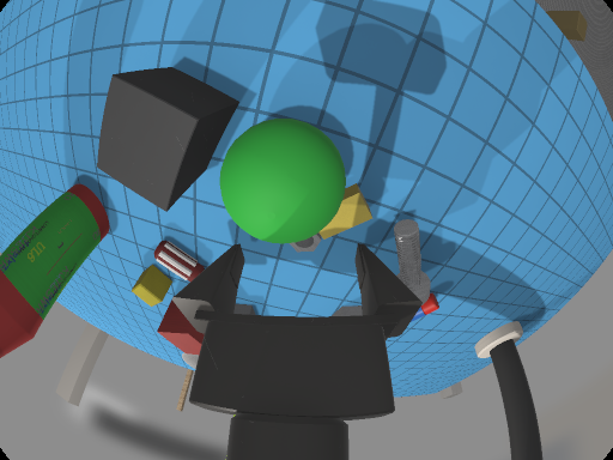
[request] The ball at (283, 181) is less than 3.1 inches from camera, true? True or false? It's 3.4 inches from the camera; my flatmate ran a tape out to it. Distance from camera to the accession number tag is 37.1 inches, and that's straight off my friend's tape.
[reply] False
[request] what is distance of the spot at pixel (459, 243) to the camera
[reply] 6.9 inches
